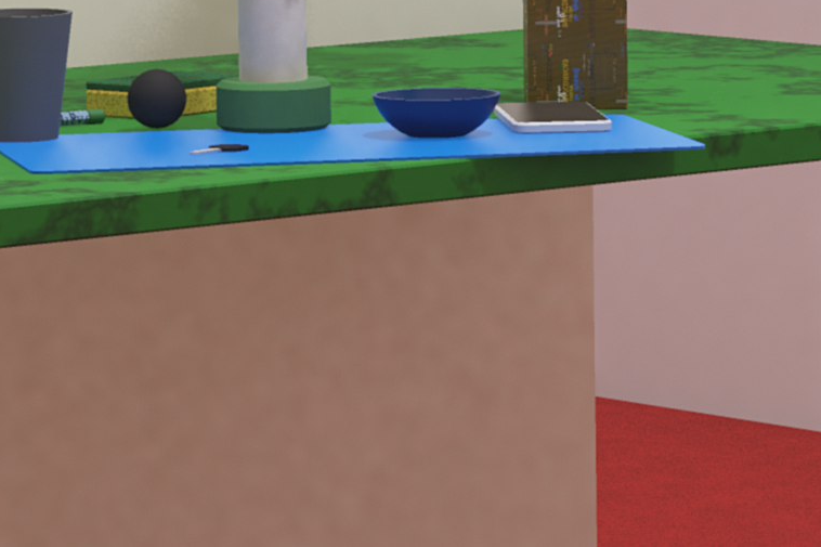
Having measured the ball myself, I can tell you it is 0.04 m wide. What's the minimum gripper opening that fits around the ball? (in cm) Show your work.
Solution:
True size = 4.0 cm (given)
So the width is 4.0 cm.
